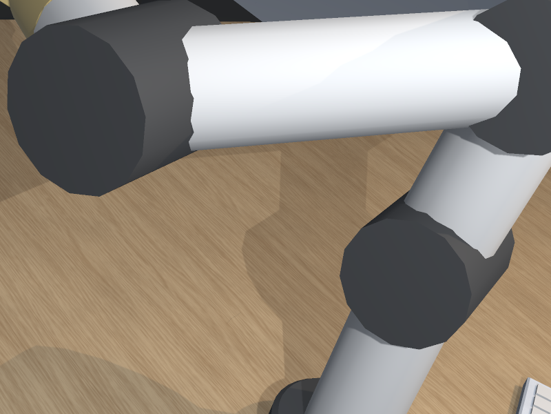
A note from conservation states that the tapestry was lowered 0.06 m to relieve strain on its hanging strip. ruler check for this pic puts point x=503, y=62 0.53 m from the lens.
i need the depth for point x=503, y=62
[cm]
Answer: 53
